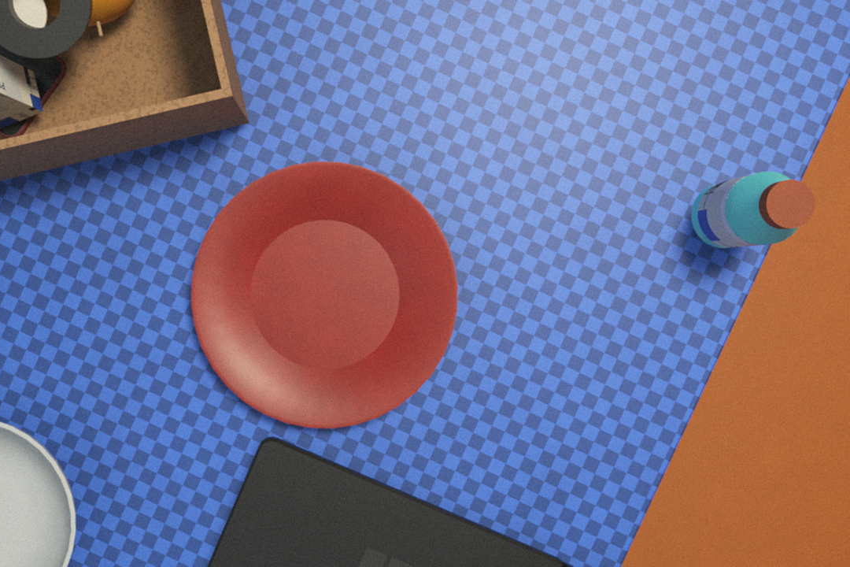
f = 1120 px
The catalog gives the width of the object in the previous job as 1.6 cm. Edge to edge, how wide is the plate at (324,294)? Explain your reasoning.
Distance from the camera: about 79.5 cm
Opposite edges: (191, 294), (457, 294)
Size in pixels = 457 - 191 = 266 px
Real size = distance from the camera * size in pixels / focal length = 79.5 * 266 / 1120 = 18.9 cm
